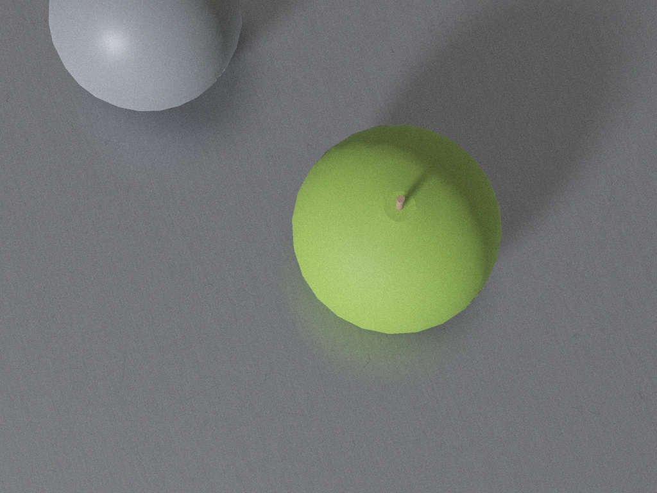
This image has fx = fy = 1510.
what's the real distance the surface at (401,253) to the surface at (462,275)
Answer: 2.3 cm
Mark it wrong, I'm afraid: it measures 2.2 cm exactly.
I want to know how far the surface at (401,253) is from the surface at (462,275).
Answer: 2.2 cm
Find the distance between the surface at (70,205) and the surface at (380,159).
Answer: 12.3 cm
